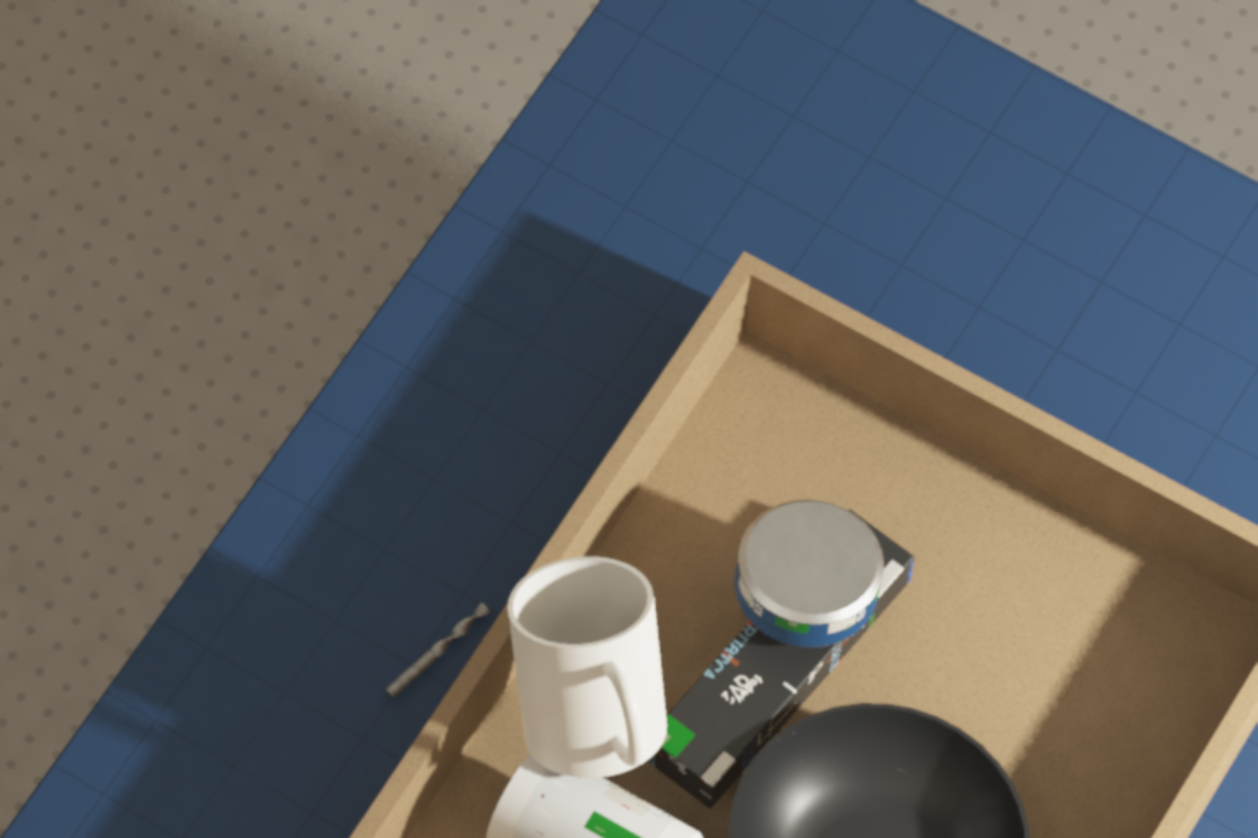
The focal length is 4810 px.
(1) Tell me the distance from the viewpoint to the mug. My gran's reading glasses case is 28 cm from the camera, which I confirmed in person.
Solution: 269 cm
